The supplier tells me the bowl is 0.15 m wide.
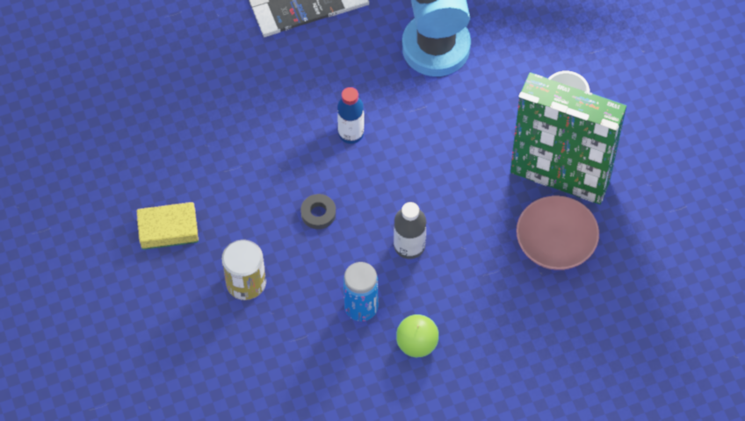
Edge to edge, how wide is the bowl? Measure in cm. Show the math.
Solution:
True span = 15.0 cm (from the question)
So the width is 15.0 cm.
